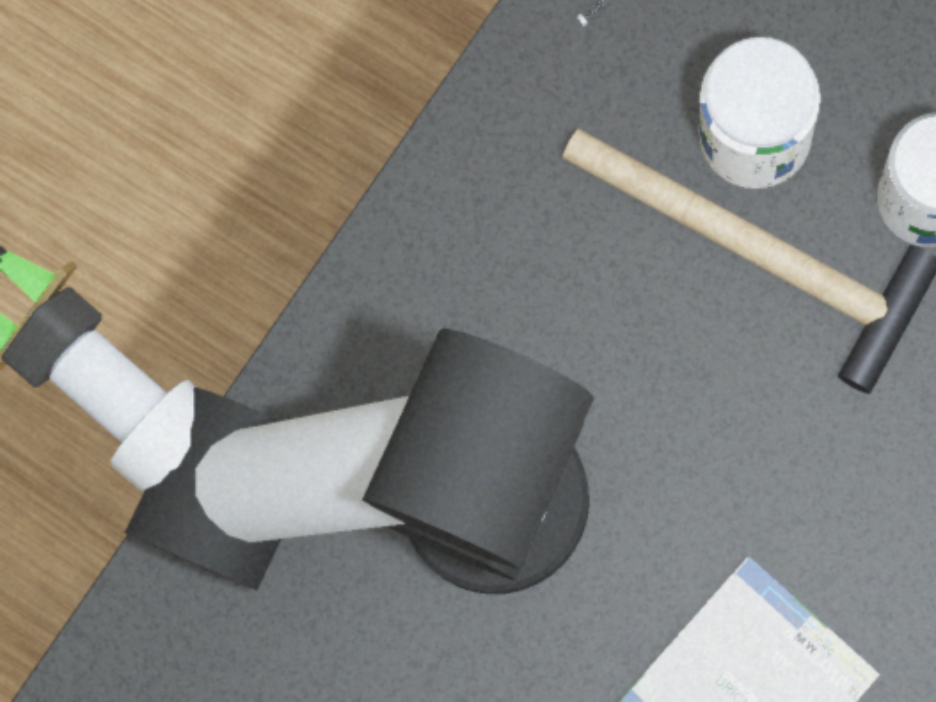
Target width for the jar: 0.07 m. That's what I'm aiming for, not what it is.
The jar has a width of 0.08 m.
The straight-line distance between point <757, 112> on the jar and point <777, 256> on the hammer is 0.13 m.
